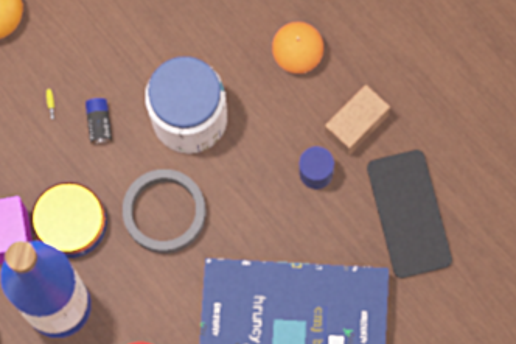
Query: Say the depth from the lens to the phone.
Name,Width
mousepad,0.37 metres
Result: Its depth is about 2.12 metres.
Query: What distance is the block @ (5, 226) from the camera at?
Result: About 2.06 metres.
